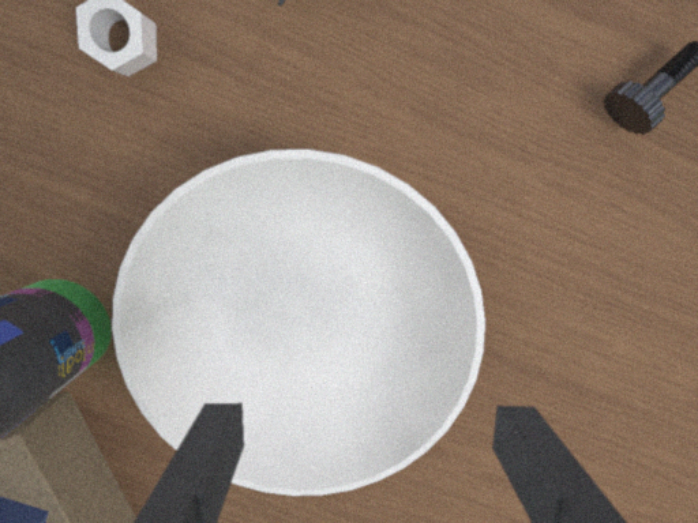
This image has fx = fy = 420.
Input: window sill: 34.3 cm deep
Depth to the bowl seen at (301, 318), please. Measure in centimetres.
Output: 20.8
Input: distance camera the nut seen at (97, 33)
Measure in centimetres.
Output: 17.3
